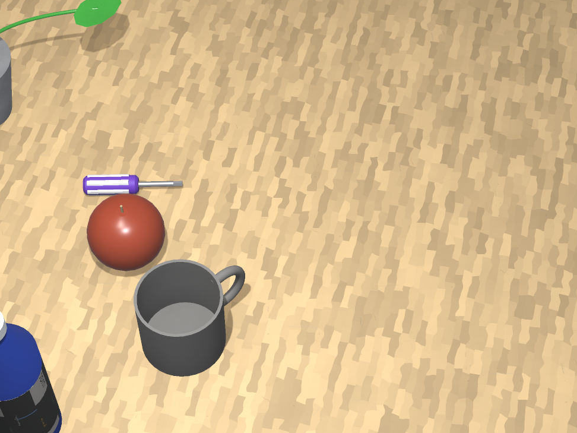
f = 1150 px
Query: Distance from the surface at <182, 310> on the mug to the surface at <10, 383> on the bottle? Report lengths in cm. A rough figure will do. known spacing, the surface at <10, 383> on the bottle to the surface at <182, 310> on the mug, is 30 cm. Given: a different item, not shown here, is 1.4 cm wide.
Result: 30
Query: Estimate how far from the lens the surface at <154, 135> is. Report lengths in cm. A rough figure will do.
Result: 162
